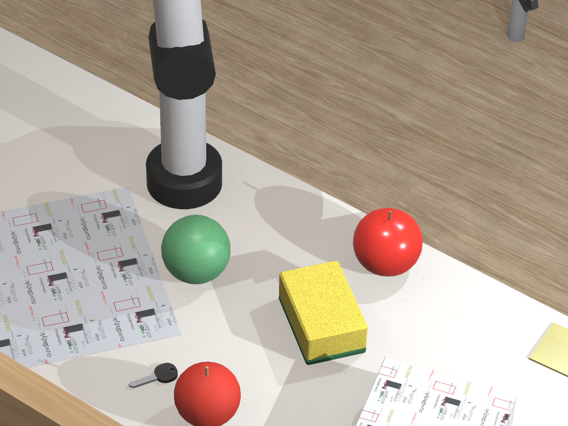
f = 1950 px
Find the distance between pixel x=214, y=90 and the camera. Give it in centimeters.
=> 308 cm
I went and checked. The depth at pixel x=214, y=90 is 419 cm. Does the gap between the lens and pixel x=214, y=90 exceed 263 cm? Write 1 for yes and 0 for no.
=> 1
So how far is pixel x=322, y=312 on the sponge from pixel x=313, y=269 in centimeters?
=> 8 cm
